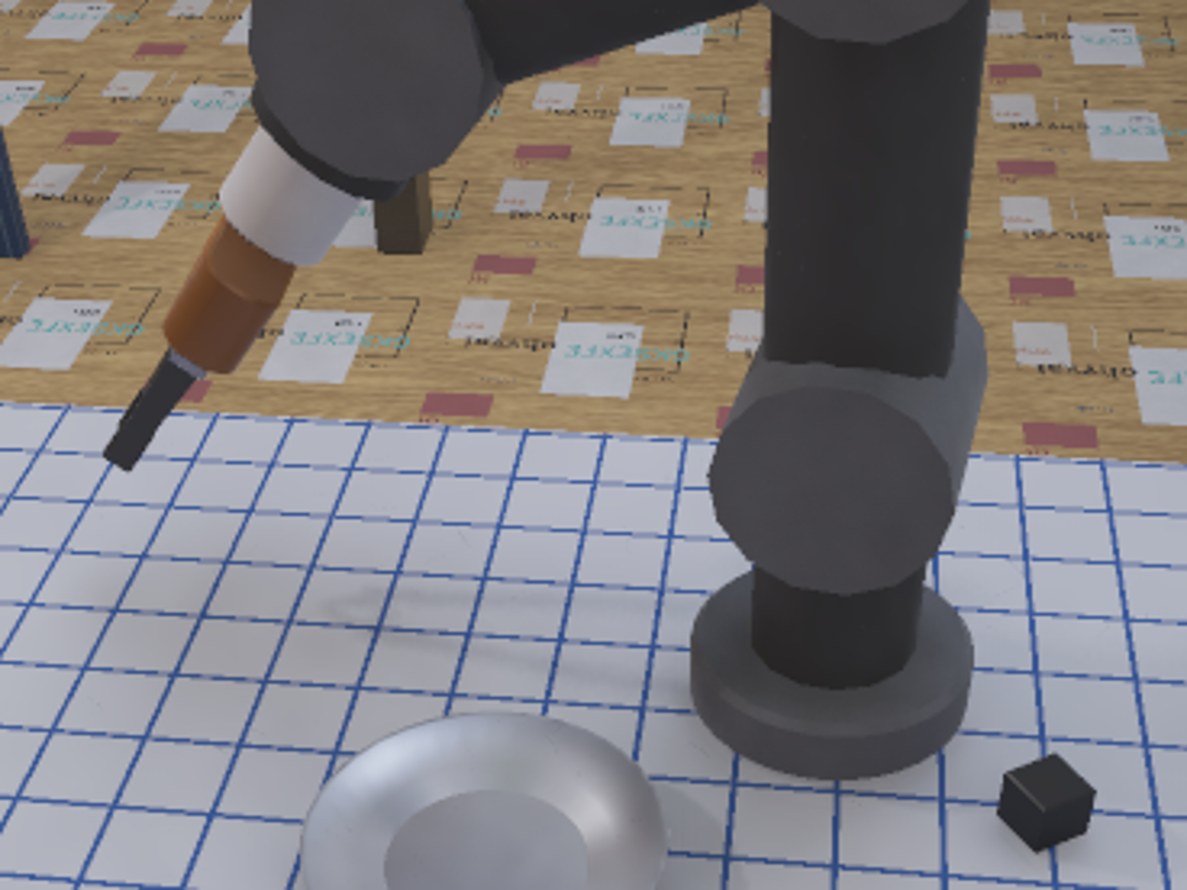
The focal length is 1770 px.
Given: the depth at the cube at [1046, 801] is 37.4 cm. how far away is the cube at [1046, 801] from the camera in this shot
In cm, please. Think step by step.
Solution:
Distance from the camera = 37.4 cm (as stated)
So the depth is 37.4 cm.
